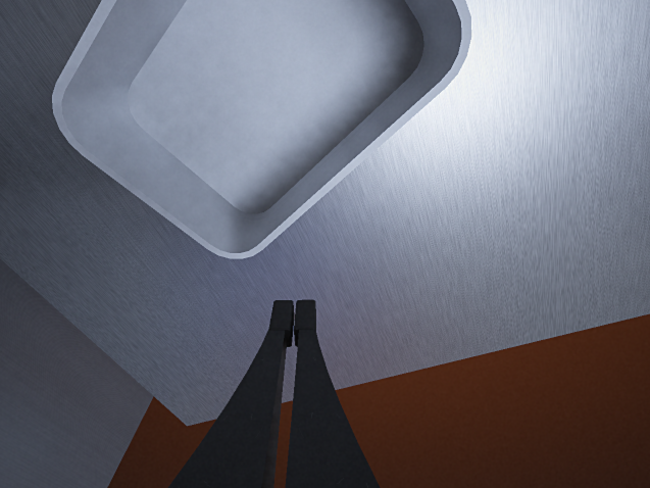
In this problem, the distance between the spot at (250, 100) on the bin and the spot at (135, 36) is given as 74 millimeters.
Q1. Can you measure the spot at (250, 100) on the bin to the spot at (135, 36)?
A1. 74 millimeters

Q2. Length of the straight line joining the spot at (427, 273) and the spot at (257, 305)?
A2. 180 millimeters

